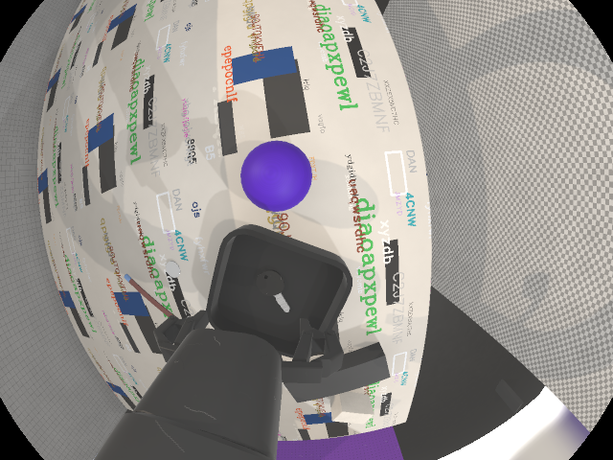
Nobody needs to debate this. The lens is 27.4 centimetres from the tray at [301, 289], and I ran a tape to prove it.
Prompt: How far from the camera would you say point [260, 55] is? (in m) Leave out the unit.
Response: 0.223

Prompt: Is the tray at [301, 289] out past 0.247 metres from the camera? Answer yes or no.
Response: yes

